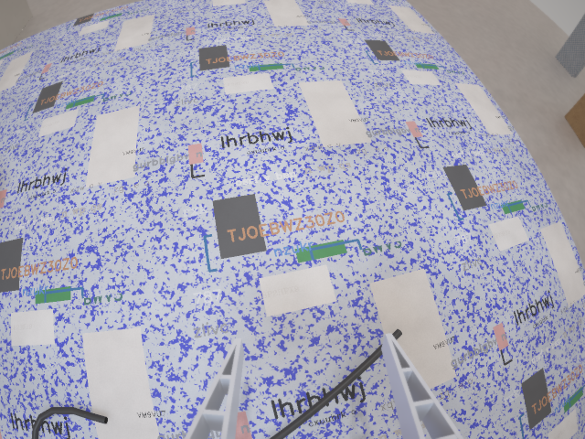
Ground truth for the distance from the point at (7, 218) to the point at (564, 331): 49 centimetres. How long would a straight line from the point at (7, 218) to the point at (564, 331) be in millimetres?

490 mm

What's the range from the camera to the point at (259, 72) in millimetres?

~274 mm

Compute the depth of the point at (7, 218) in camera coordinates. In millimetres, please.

~184 mm

